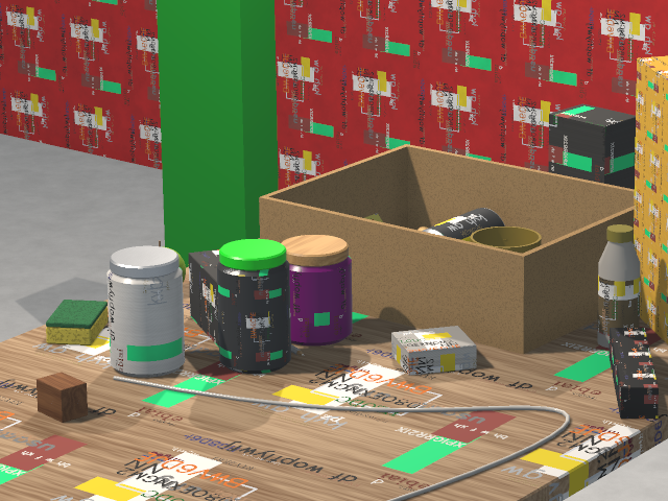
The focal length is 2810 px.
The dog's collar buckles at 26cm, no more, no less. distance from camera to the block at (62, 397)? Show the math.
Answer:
Real size ≈ 5.5 cm
Edge pixels: (38, 398), (86, 395)
Size in the image = √((86 - 38)² + (398 - 395)²) = 48 px
Distance from the camera = focal length × real size / size in the image = 2810 × 5.5 / 48 = 322.0 cm
